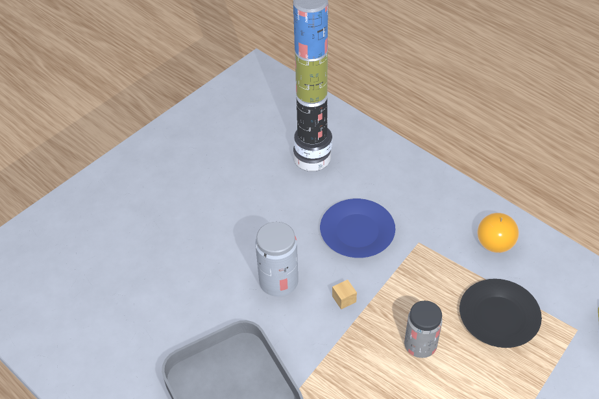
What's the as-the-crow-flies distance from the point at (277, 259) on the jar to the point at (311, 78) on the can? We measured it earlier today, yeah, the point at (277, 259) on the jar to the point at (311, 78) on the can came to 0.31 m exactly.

0.31 m

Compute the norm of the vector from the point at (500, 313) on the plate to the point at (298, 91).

~0.49 m

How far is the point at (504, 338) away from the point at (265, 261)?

~0.39 m

